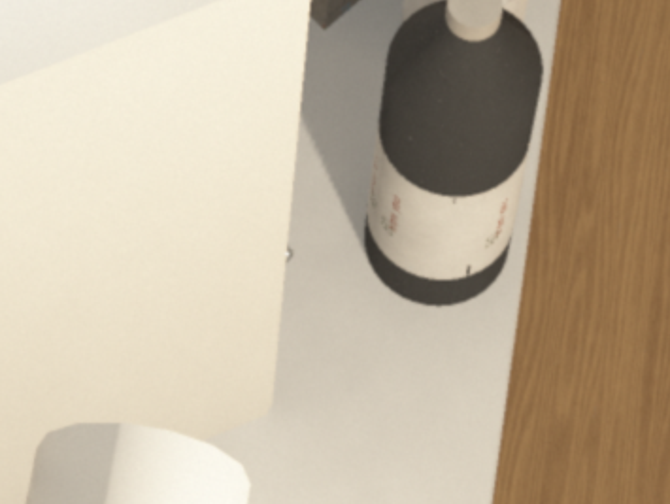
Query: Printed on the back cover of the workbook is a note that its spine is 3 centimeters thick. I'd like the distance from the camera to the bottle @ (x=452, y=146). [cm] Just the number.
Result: 265
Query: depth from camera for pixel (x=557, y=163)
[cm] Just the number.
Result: 389
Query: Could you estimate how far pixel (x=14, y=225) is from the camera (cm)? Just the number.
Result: 241
